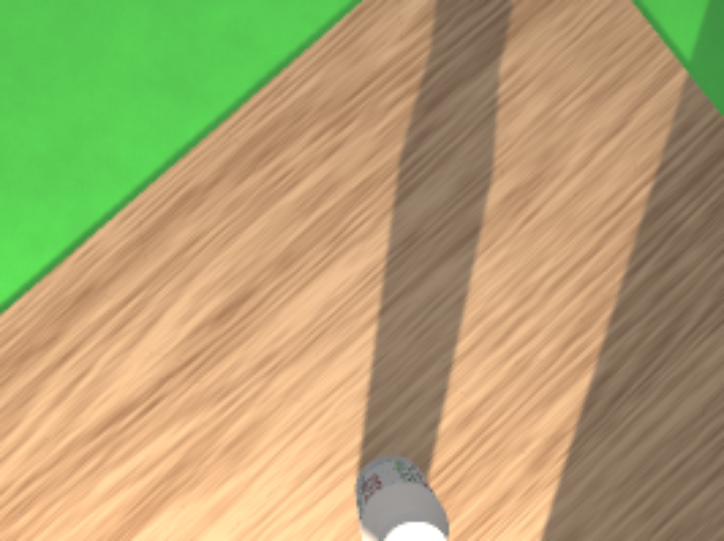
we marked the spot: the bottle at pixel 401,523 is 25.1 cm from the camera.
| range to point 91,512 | 34 cm |
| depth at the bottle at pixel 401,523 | 25.1 cm |
